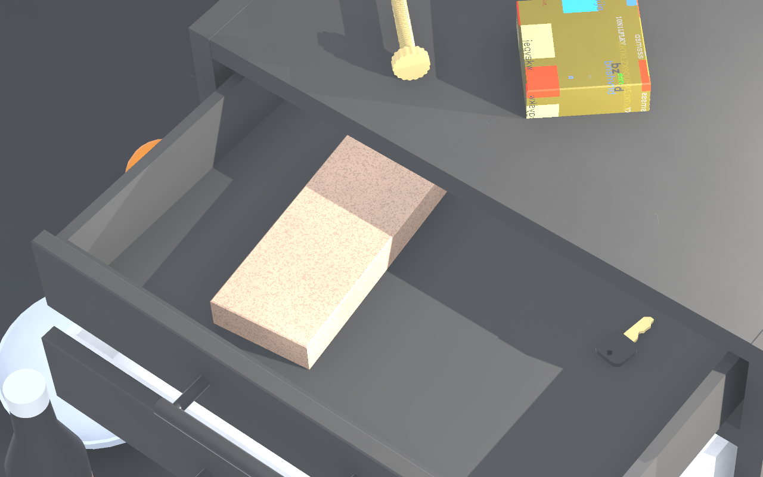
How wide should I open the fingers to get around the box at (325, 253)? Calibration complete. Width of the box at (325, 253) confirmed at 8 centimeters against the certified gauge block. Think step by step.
Real size ≈ 8.0 cm, as given
So the width is 8.0 cm.
